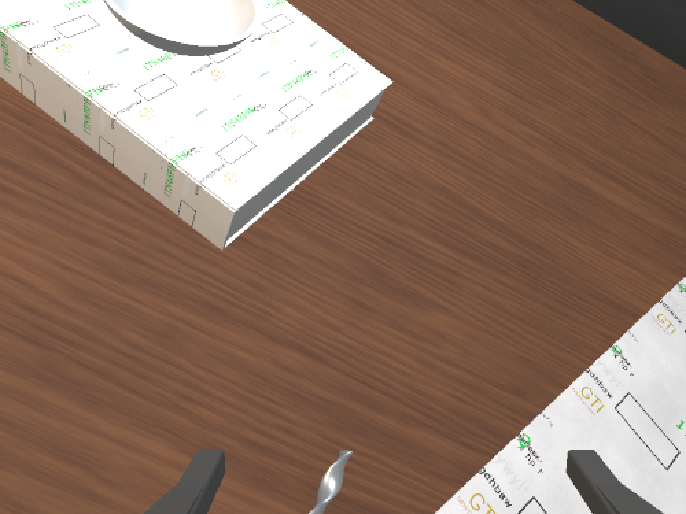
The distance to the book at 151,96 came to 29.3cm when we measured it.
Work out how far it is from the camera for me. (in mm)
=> 293 millimeters.
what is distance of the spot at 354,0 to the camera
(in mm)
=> 475 millimeters.
